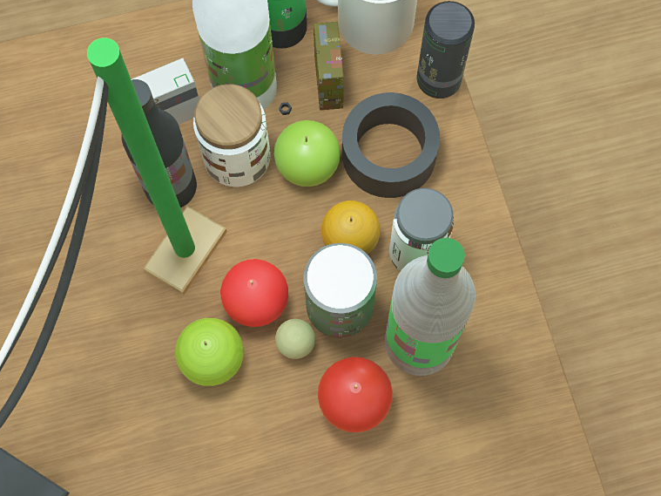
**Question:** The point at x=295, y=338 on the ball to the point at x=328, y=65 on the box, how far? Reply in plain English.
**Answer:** I get 30.4 centimetres.

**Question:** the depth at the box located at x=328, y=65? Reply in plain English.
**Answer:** Around 119.4 centimetres.

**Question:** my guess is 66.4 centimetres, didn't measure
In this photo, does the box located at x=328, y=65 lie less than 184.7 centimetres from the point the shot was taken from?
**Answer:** Yes.

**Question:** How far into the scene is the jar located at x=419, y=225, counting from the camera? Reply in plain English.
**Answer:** Maybe 108.7 centimetres.

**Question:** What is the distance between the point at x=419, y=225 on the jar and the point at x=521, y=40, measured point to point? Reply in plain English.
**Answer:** Approximately 130.8 centimetres.

